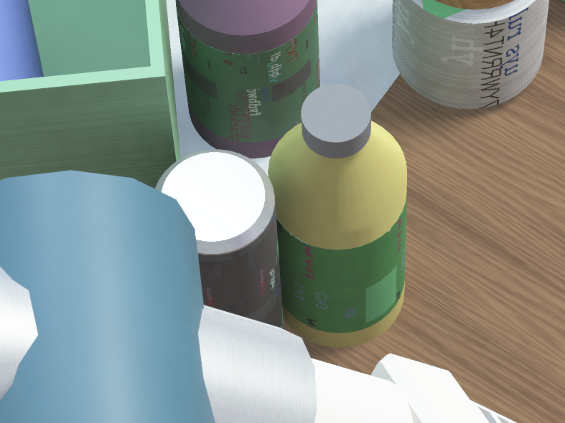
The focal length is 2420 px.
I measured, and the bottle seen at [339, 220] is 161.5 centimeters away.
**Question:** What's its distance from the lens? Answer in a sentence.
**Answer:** Along the camera's viewing axis, the bottle seen at [339, 220] is 161.5 centimeters out.

